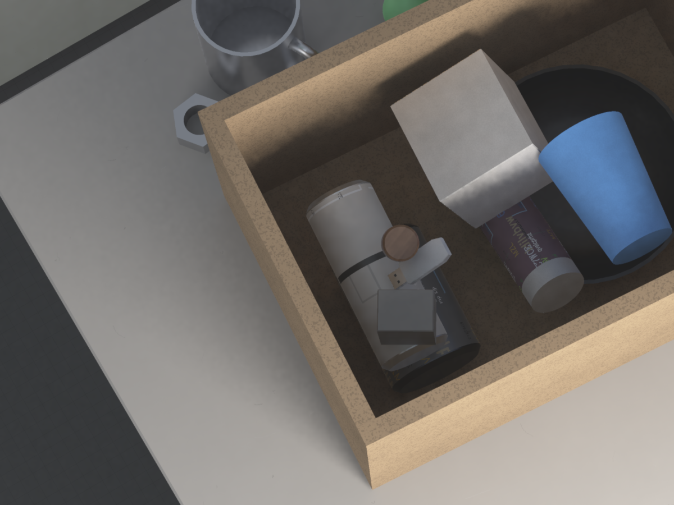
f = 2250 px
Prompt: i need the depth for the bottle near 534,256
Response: The bottle near 534,256 has a depth from the camera of 5.3 feet.

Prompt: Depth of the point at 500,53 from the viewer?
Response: The depth of the point at 500,53 is 5.6 feet.

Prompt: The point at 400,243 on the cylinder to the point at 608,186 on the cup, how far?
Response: Going straight from the point at 400,243 on the cylinder to the point at 608,186 on the cup covers 0.5 feet.

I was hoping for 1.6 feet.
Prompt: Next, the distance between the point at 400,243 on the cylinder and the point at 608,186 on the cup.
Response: Taking depth into account, the point at 400,243 on the cylinder and the point at 608,186 on the cup are 0.5 feet apart.

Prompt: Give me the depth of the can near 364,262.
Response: The depth of the can near 364,262 is 5.3 feet.

